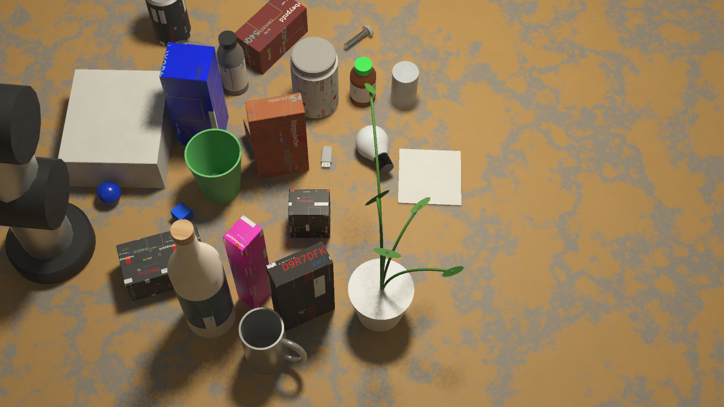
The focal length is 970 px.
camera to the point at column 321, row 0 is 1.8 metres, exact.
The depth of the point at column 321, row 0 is 1.8 metres.
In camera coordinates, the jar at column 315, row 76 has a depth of 1.6 metres.
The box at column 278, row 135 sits 1.5 metres from the camera.
